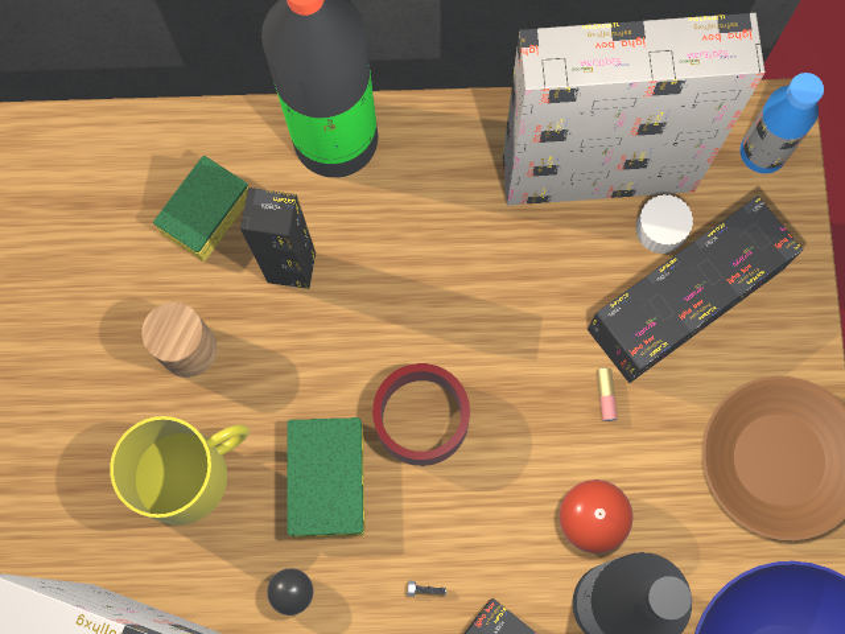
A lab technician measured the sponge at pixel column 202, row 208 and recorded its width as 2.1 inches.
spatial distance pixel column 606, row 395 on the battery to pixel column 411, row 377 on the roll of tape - 6.3 inches.
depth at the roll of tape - 39.8 inches.
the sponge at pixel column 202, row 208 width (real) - 2.1 inches.
